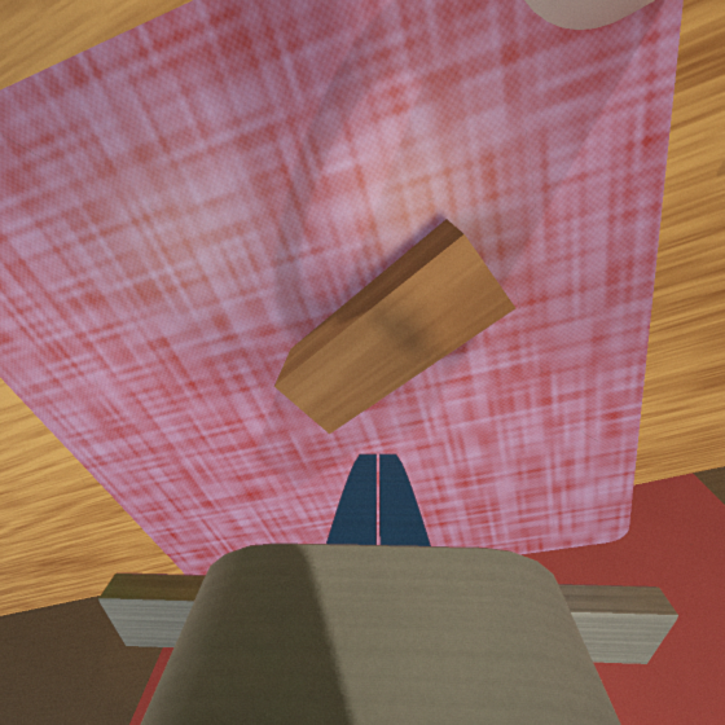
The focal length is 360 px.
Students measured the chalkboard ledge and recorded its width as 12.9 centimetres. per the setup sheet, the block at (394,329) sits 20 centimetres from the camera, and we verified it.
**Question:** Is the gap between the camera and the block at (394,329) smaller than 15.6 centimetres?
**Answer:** No.

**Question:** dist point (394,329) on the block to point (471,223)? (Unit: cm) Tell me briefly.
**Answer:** 8.5 centimetres

